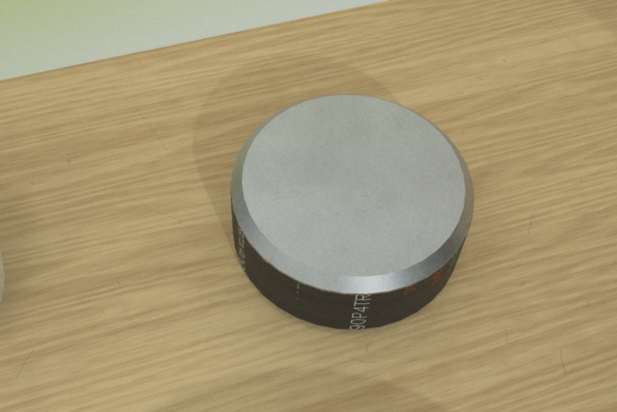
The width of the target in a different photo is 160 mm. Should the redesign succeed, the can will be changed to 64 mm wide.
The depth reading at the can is 279 mm.
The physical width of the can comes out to 83 mm.
